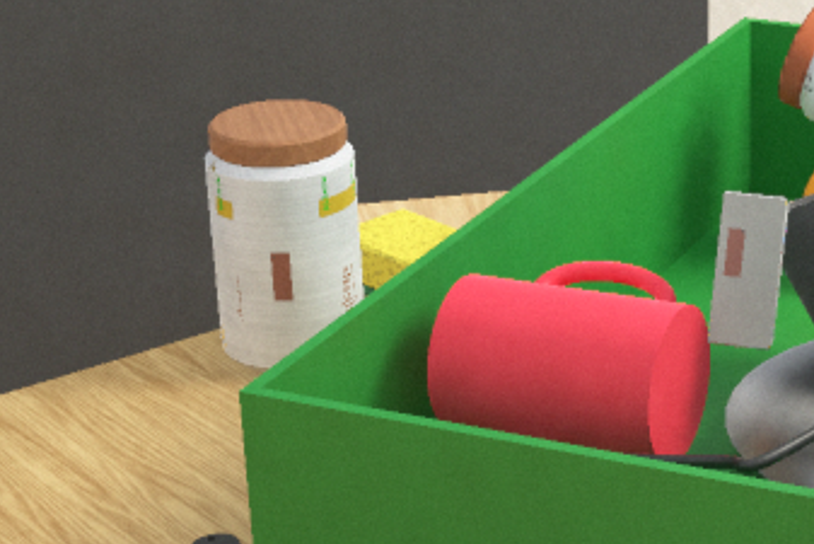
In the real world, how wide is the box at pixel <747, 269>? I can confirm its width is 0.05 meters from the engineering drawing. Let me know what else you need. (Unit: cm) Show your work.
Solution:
Physical span ≈ 5.0 cm (as stated)
Answer: 5.0 cm
